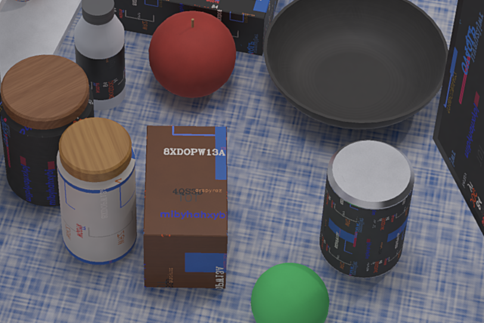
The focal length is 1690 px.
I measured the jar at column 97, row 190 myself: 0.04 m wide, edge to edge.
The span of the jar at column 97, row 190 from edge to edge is 0.04 m.
